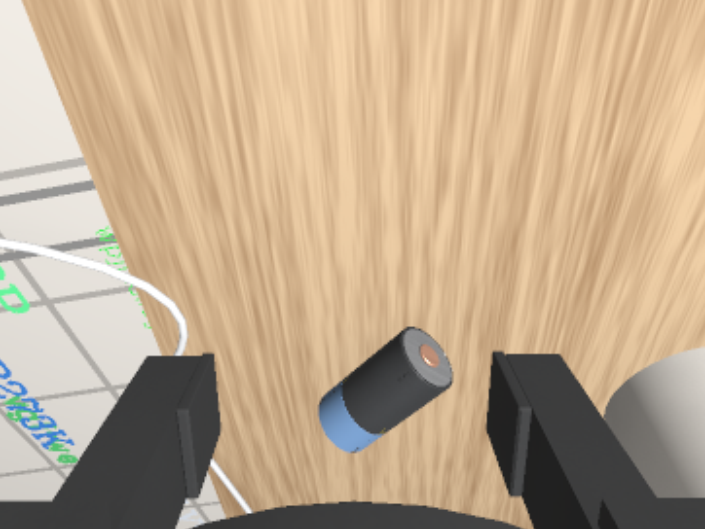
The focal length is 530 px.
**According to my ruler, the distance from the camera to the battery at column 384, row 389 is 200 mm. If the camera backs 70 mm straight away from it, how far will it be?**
270 mm

